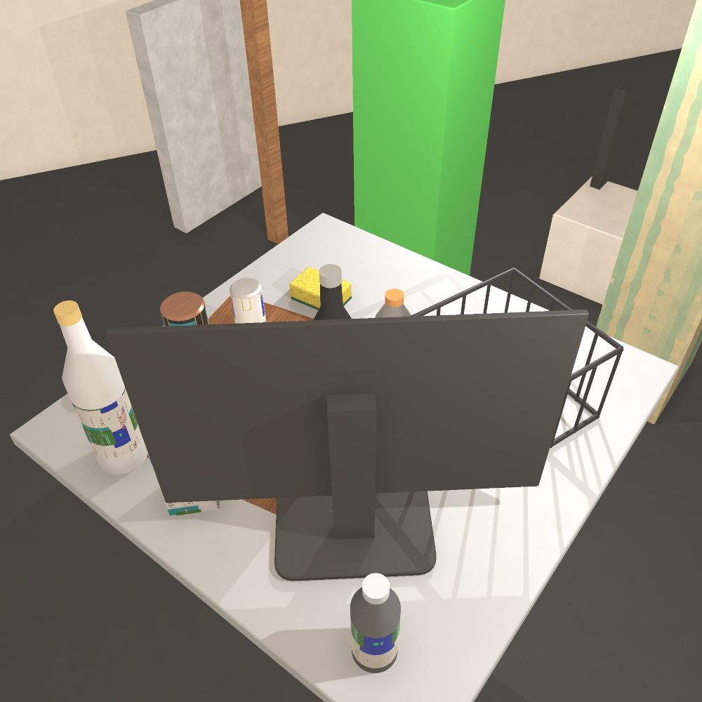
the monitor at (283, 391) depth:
80.1 centimetres
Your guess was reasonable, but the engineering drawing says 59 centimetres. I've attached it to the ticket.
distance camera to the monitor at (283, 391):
59 centimetres
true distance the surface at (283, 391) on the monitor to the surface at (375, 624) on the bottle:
20.3 centimetres
